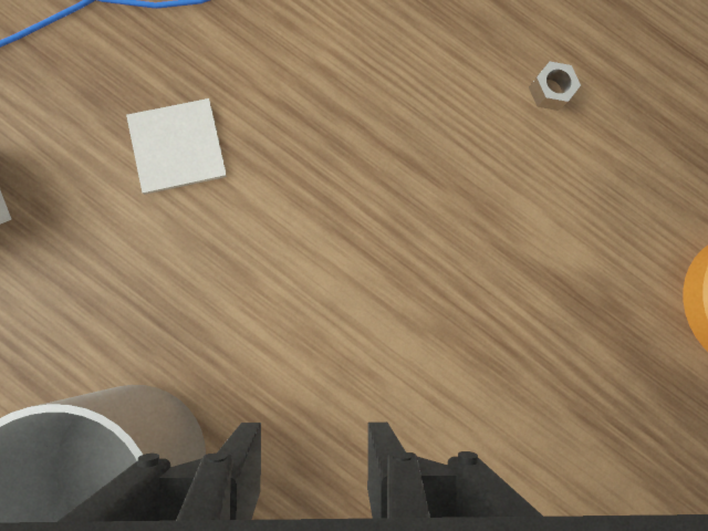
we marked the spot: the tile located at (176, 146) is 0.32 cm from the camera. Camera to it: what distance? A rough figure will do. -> About 0.32 m, going by the photo. Is 0.32 cm a typo?
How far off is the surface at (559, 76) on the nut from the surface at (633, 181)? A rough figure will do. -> 0.09 m
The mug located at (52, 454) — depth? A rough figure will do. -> 0.28 m
